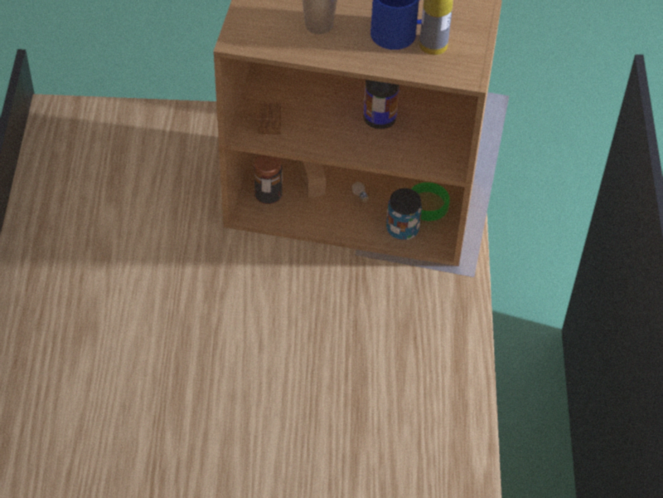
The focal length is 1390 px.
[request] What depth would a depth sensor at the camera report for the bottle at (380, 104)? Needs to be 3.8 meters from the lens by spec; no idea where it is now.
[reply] 2.84 meters
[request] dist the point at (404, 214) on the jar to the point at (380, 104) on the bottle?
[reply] 0.27 meters
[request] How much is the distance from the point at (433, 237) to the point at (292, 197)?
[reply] 0.33 meters
